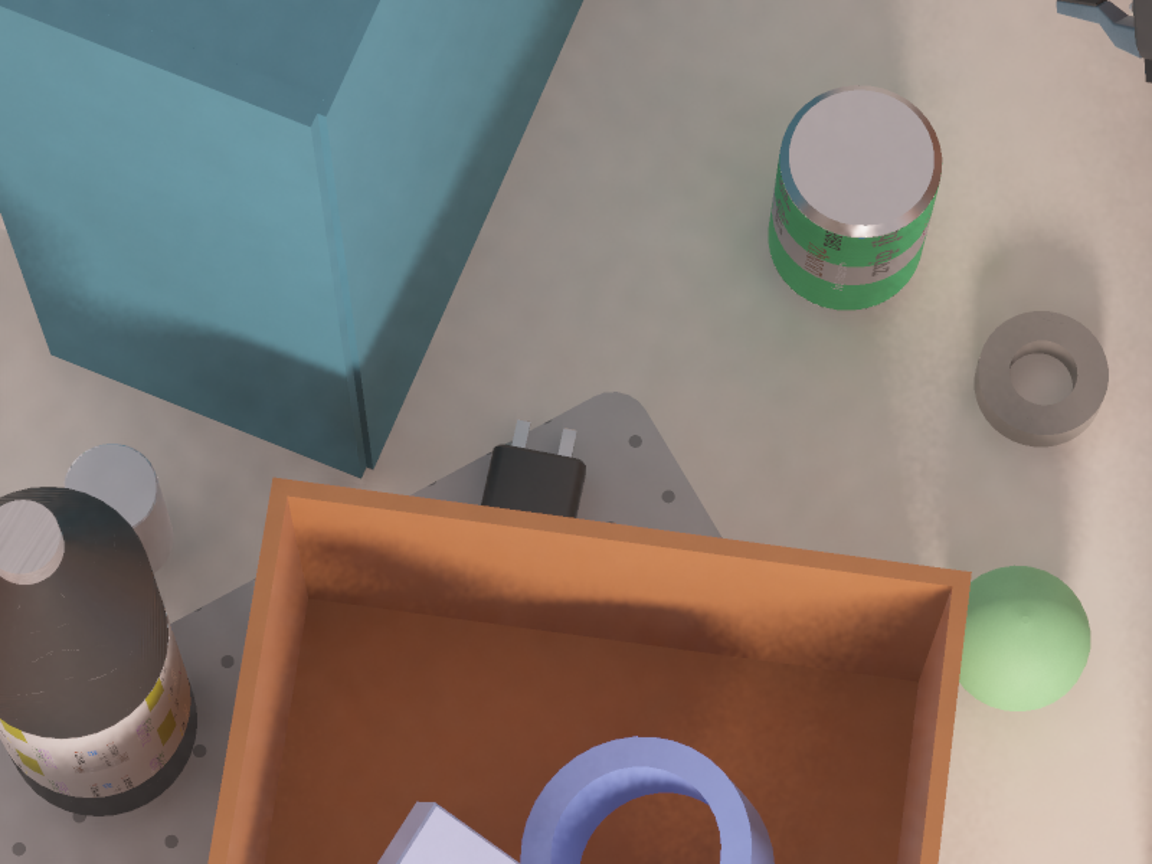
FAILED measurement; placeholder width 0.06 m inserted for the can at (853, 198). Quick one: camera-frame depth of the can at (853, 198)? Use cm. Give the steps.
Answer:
True size ~ 7.3 cm
Edges: (774, 180), (930, 215)
Apparent size = sqrt((930 - 774)**2 + (215 - 180)**2) = 160 px
Focal length ~ 4170 px
Distance from the camera = focal length * true size / apparent size = 4170 * 7.3 / 160 = 190.3 cm
